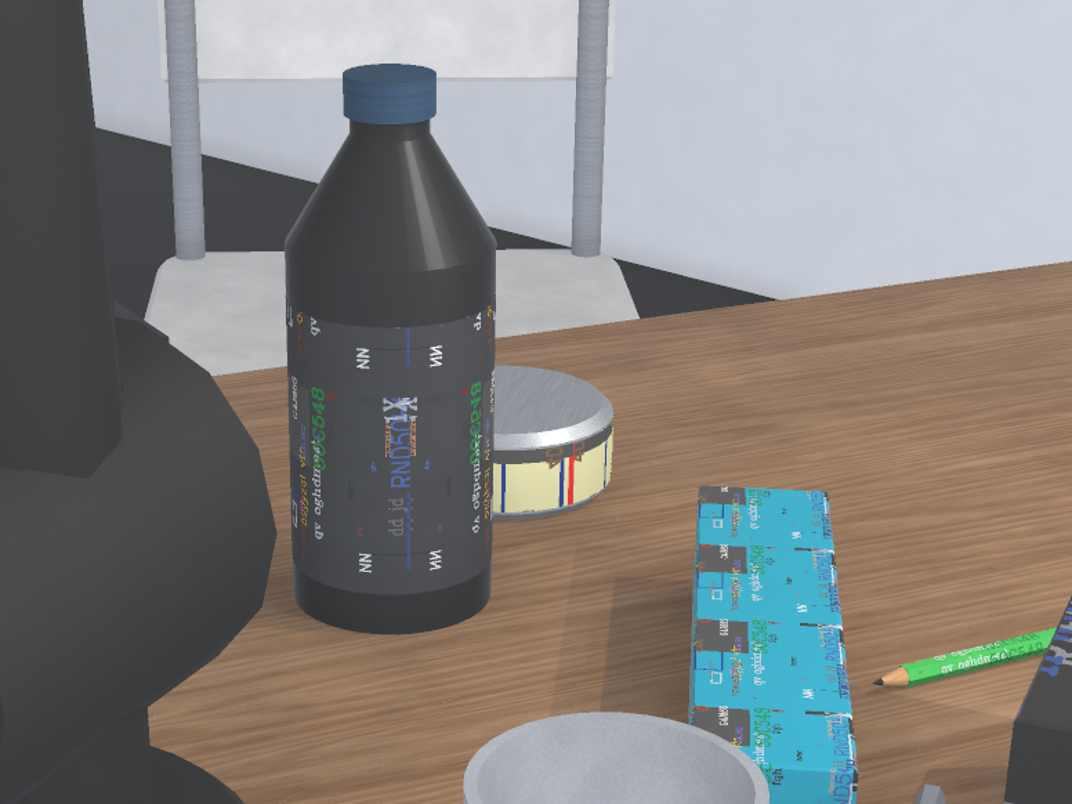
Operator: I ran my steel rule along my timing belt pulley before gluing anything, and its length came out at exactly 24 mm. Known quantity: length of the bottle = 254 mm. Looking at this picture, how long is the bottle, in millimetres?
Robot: 254 mm
